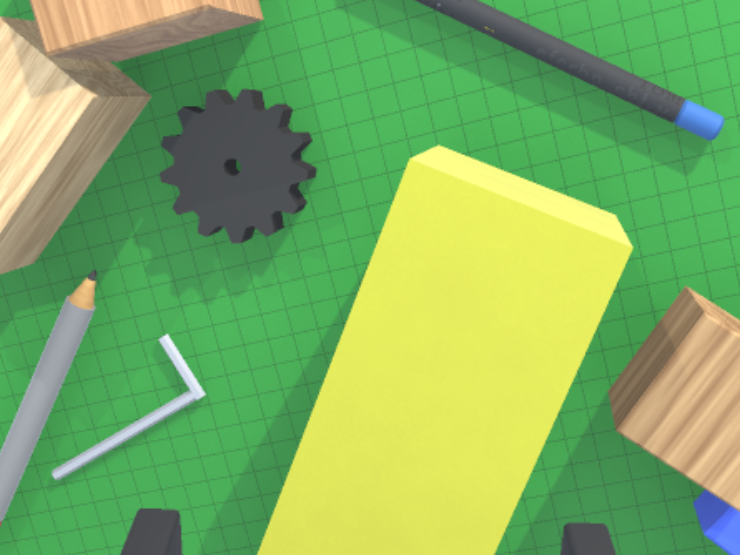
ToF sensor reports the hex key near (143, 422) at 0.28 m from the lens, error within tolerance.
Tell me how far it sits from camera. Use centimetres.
28 centimetres
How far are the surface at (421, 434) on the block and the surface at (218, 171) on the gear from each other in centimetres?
about 8.8 centimetres
